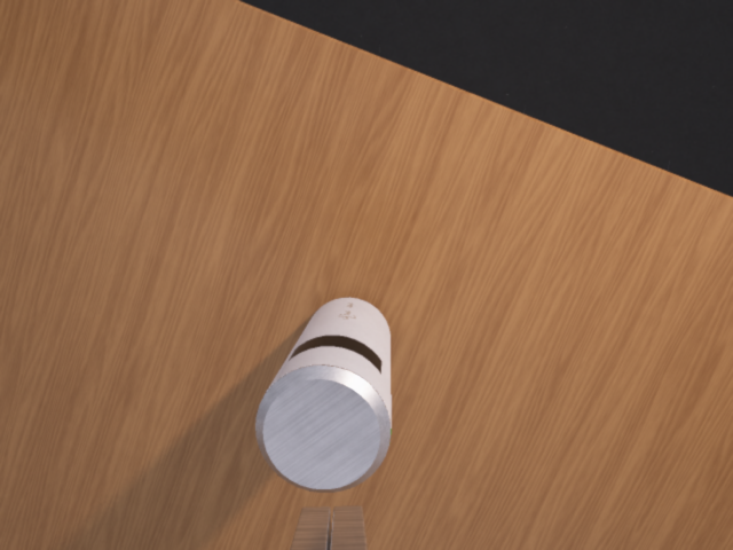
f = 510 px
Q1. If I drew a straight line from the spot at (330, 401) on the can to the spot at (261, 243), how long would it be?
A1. 153mm.

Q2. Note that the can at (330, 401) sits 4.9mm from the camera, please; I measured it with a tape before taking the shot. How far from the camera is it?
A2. It looks closer to 191mm, so I'd double-check that 4.9mm.

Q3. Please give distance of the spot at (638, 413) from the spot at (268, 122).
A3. 296mm.

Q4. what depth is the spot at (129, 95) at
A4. 307mm.

